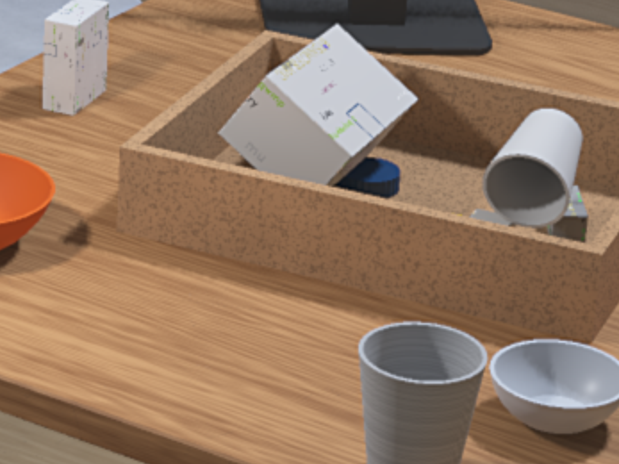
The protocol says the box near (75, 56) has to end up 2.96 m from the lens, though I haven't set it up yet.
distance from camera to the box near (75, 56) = 2.27 m.
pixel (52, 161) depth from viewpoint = 2.2 m.
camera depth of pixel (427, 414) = 1.7 m.
